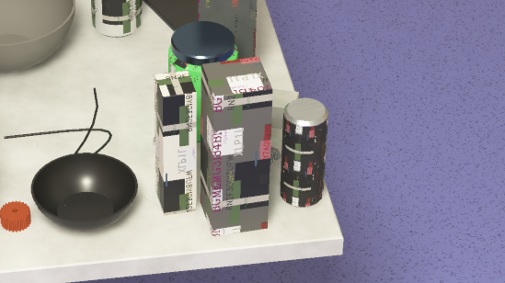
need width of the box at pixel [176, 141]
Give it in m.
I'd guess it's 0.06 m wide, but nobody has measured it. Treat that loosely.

Something like 0.05 m.

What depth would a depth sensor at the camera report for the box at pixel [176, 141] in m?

Looks like 2.05 m.

